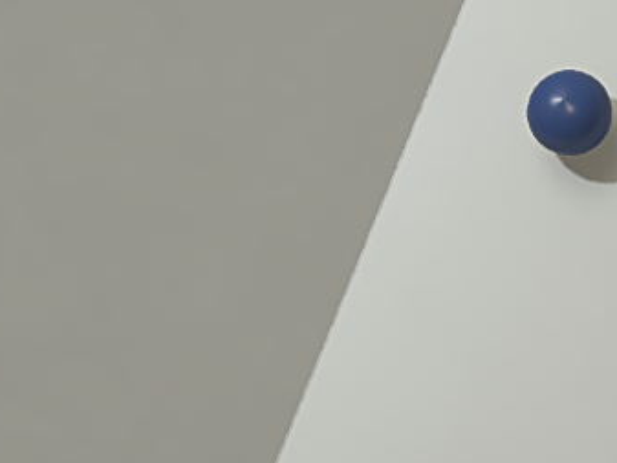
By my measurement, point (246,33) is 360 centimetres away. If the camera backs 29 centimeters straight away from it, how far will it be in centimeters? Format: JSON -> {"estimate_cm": 389}
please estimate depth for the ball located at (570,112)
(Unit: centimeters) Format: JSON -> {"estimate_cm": 287}
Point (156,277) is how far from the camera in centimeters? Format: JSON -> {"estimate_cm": 357}
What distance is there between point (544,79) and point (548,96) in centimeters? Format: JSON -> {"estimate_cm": 1}
